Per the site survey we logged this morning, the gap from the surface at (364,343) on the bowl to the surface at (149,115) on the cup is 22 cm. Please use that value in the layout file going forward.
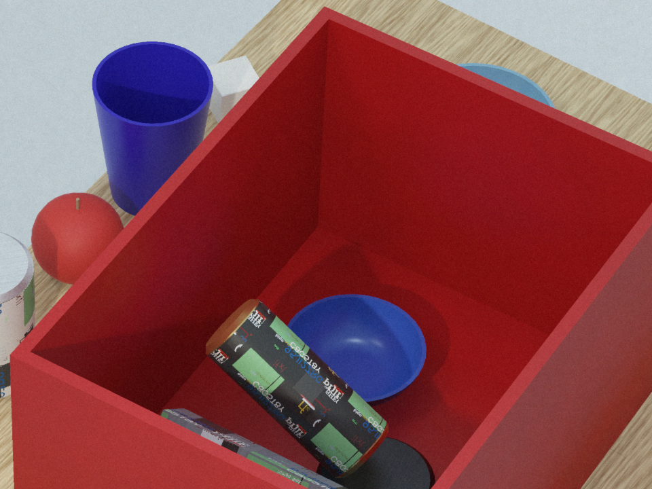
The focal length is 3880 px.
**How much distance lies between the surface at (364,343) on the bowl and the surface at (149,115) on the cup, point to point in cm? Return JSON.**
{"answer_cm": 22}

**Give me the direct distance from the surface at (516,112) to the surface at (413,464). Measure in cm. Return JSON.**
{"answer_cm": 22}

